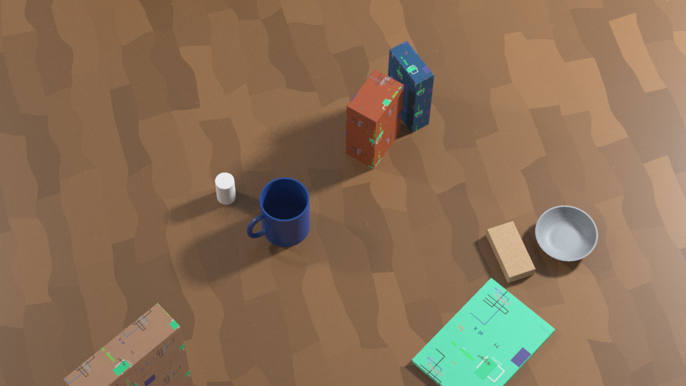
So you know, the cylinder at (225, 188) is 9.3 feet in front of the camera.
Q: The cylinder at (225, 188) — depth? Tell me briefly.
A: That's 9.3 feet.
